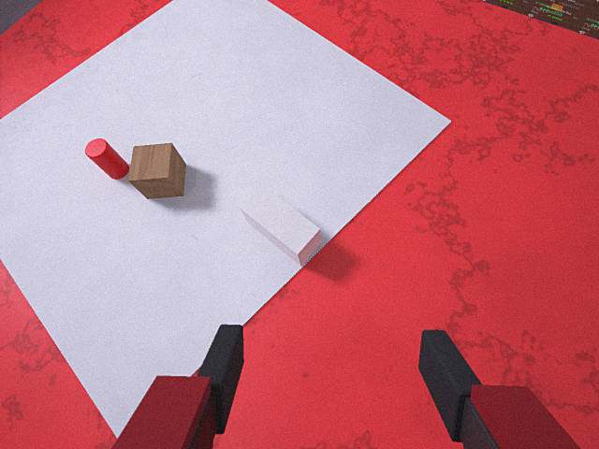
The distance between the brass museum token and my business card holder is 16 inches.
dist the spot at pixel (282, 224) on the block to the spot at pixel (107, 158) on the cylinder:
6.4 inches
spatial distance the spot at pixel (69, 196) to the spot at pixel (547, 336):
15.8 inches
